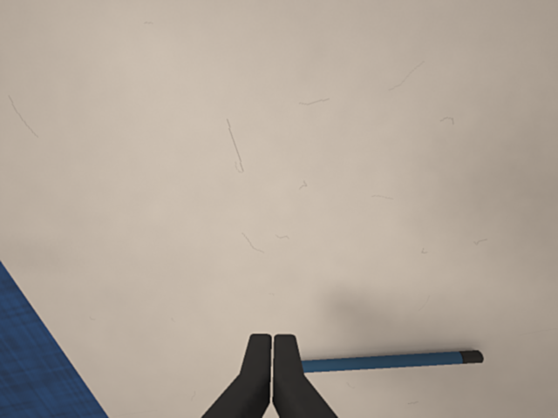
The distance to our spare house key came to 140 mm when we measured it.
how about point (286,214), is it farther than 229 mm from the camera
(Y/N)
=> N
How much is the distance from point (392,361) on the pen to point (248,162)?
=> 155 mm
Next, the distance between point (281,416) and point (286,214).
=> 95 mm
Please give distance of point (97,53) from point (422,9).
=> 151 mm
